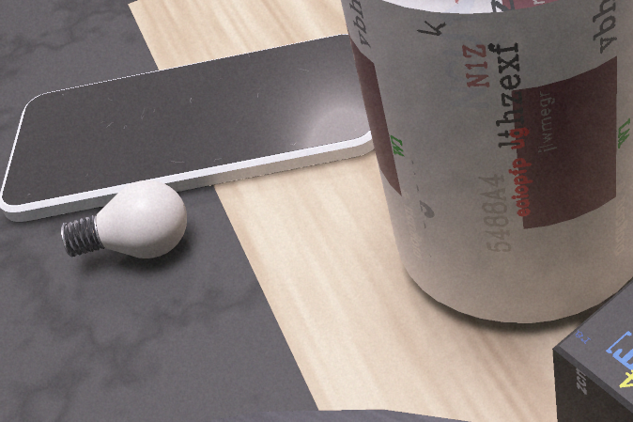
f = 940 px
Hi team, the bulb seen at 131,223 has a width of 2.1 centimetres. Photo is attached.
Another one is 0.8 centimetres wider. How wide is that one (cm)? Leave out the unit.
2.9
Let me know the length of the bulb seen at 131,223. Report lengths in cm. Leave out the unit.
3.5
